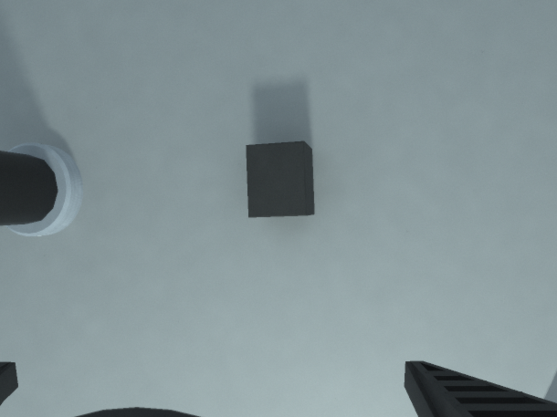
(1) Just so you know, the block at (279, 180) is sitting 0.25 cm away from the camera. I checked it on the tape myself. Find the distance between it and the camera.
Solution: Roughly 32.1 cm. The 0.25 cm figure must have the wrong number or unit.
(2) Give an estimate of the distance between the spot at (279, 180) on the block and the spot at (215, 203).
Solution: 8.7 cm
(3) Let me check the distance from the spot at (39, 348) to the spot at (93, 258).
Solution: 10.9 cm
